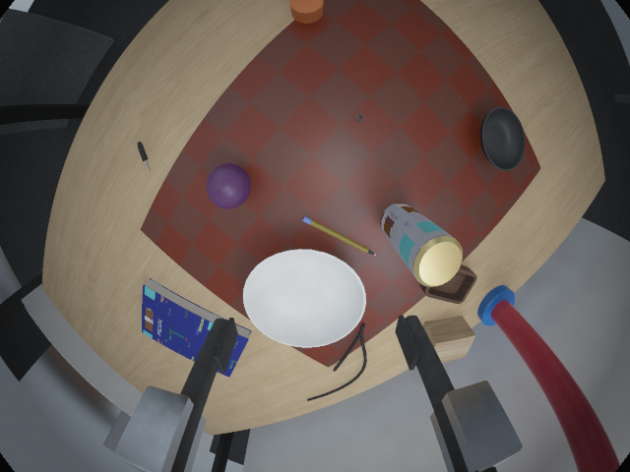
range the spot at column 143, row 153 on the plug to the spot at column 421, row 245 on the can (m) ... 0.384
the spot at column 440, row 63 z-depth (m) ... 0.236
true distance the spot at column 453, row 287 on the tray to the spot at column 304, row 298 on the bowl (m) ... 0.255
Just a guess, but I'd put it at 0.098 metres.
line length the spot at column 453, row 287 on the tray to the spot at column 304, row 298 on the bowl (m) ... 0.255
